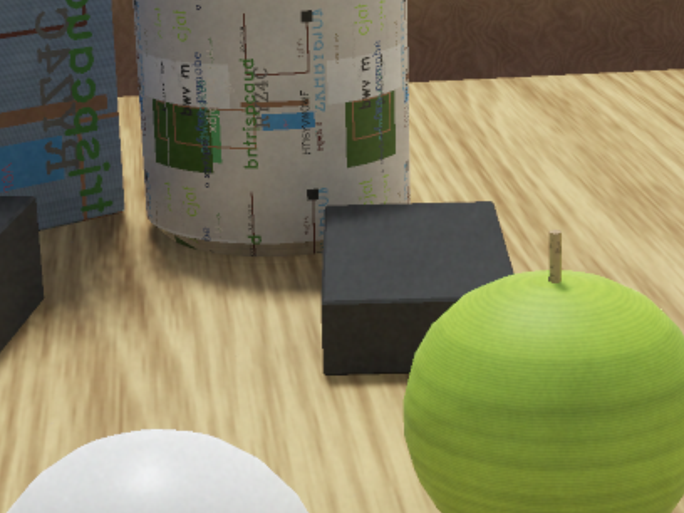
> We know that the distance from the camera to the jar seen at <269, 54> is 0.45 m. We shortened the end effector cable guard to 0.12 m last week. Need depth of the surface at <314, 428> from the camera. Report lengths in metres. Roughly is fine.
0.36 m.
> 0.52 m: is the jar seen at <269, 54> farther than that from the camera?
No.
